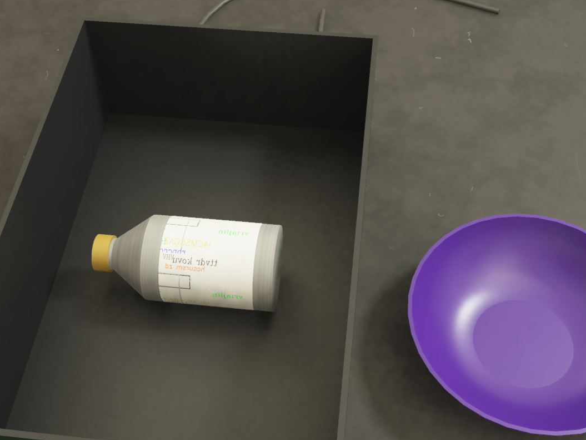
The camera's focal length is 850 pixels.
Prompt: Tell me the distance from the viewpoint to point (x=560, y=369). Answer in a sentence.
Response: Measured from the camera, point (x=560, y=369) is 0.663 m away.

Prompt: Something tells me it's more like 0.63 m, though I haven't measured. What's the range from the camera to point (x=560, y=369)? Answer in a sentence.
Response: The camera sees point (x=560, y=369) at a depth of 0.663 m.

